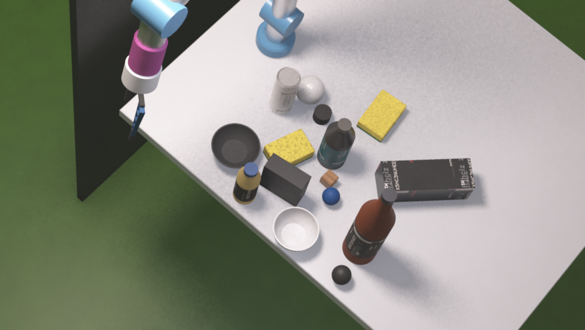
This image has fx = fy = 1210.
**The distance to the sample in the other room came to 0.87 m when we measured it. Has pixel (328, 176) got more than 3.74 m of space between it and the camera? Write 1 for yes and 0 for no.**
0

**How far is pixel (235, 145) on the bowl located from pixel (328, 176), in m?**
Approx. 0.22 m.

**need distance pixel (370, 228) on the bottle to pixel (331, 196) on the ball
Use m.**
Approx. 0.21 m.

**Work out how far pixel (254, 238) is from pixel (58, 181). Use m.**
Approx. 0.56 m.

